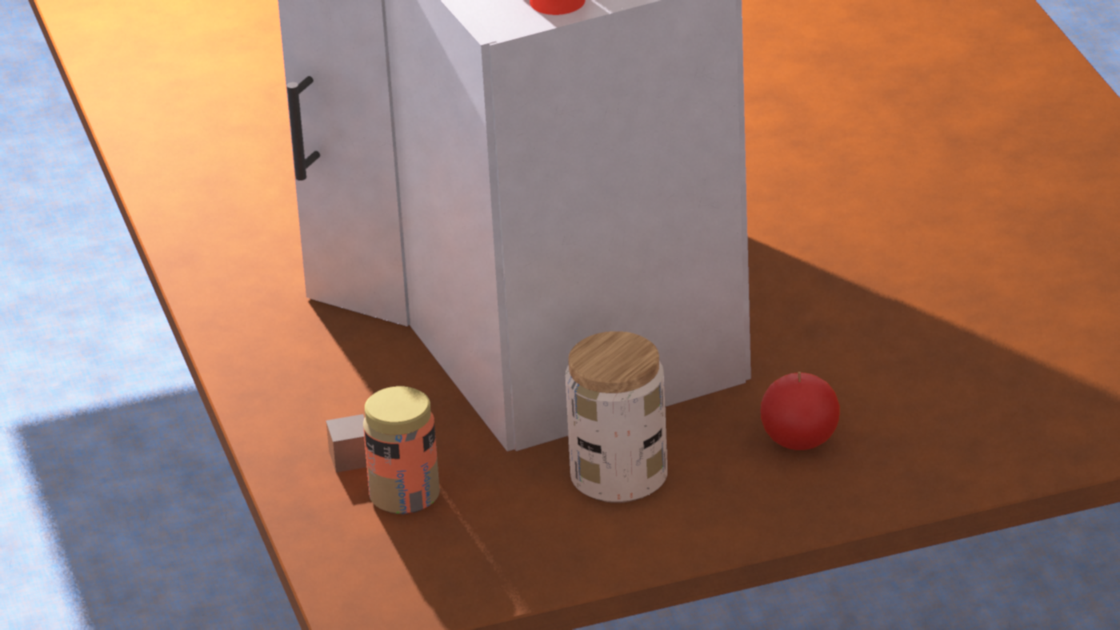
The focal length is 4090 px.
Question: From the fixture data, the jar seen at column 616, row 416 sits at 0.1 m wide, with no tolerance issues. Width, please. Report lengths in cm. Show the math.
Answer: Physical size = 10.0 cm (given)
There's nothing to calculate: the width is 10.0 cm.
